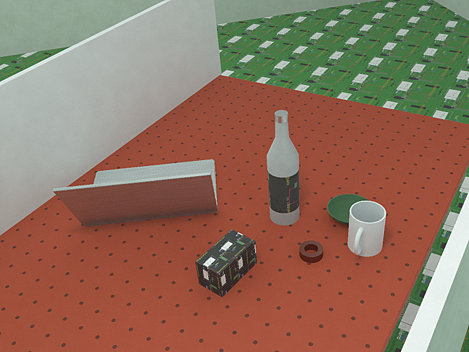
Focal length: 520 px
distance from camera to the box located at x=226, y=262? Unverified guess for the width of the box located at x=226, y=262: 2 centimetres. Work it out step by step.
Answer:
Real size: about 9.6 cm
Edges: (212, 247), (241, 277)
Size in the image = sqrt((241 - 212)^2 + (277 - 247)^2) = 42 px
Distance from the camera = focal length * real size / size in the image = 520 * 9.6 / 42 = 118.9 cm
